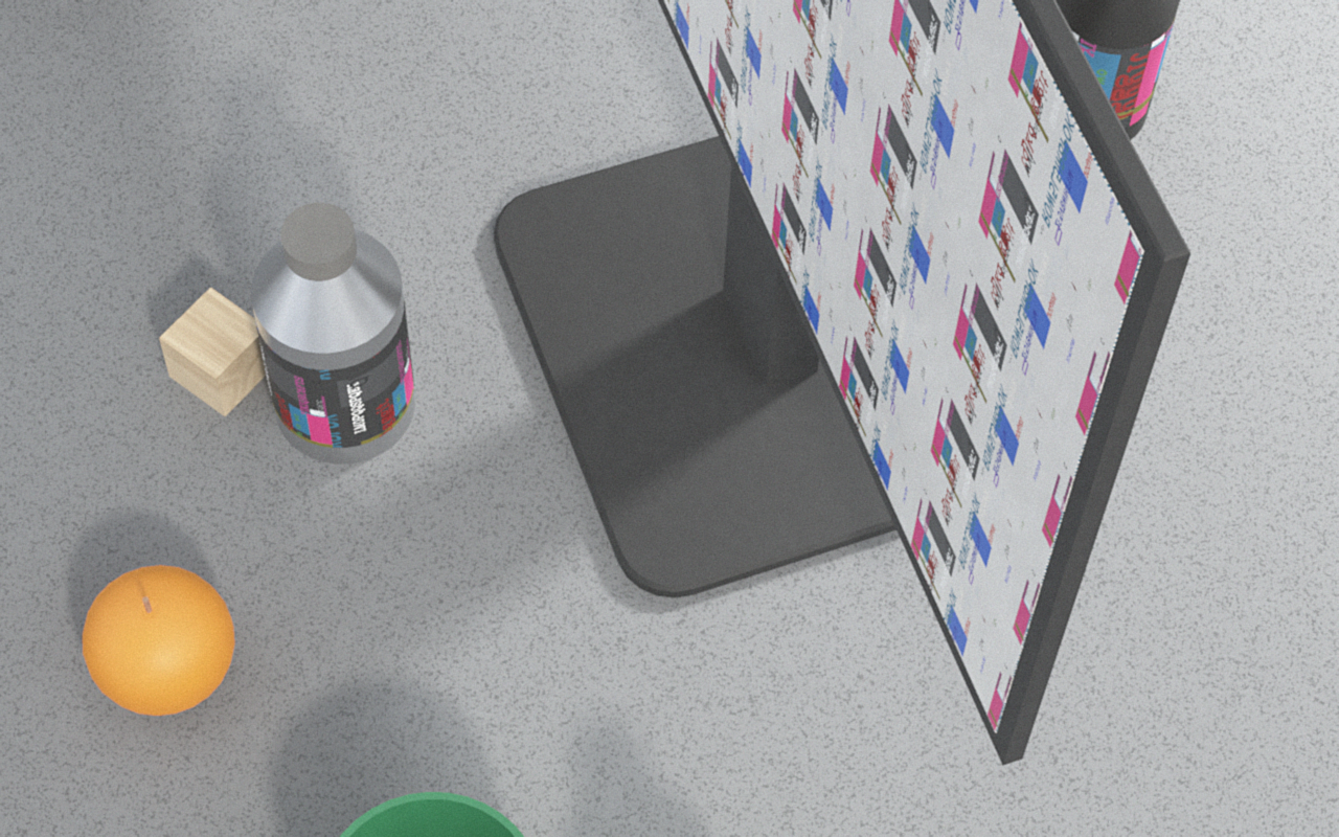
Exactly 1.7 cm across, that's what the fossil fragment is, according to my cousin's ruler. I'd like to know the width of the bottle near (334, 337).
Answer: 6.2 cm
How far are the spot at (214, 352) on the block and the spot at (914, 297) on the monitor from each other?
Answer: 39.8 cm
